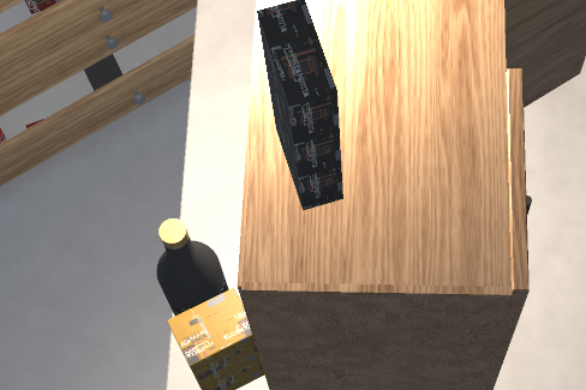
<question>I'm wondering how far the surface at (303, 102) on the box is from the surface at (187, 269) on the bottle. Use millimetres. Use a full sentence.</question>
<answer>The straight-line distance between the surface at (187, 269) on the bottle and the surface at (303, 102) on the box is 536 mm.</answer>
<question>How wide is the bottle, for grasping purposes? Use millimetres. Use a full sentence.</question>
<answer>In reality, the bottle is 70 mm wide.</answer>
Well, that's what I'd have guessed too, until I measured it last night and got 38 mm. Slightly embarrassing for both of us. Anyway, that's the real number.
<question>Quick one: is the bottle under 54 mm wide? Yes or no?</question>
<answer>yes</answer>
